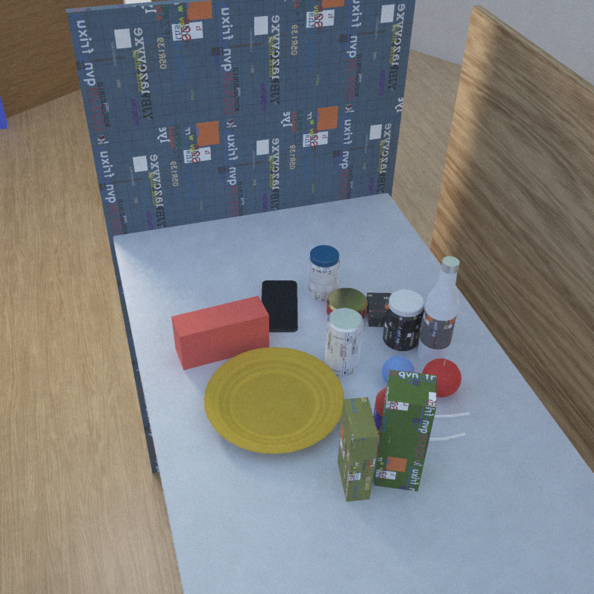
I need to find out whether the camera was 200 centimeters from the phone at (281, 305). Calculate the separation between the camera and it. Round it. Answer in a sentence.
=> The distance from the camera to the phone at (281, 305) is 153 centimeters.
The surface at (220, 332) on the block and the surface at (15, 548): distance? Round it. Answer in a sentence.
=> The direct distance between the surface at (220, 332) on the block and the surface at (15, 548) works out to 121 centimeters.
